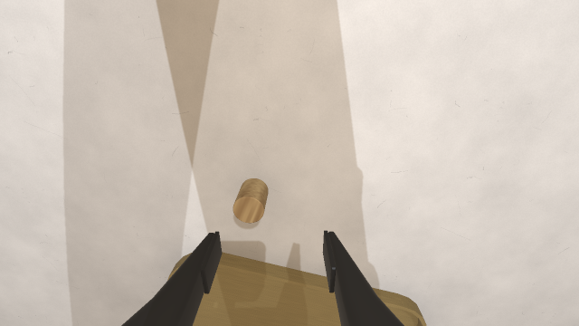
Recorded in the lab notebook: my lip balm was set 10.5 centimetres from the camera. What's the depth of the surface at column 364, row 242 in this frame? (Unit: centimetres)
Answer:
22.9
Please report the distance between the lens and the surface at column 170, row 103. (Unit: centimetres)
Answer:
18.4
